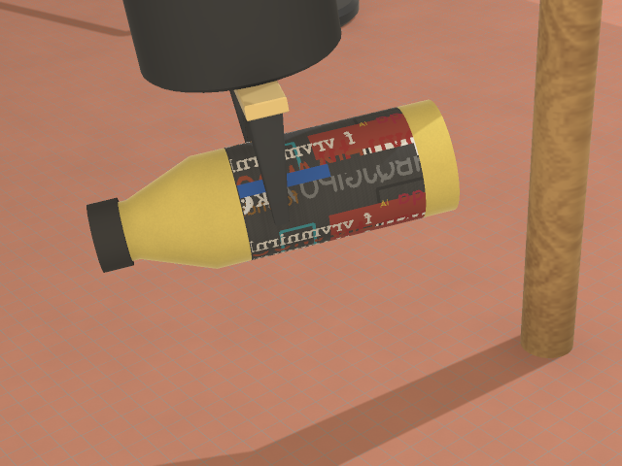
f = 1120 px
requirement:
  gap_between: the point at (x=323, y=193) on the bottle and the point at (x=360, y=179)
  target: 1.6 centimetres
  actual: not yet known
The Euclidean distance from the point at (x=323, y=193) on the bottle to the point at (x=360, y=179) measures 1.7 centimetres.
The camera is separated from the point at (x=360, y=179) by 46.6 centimetres.
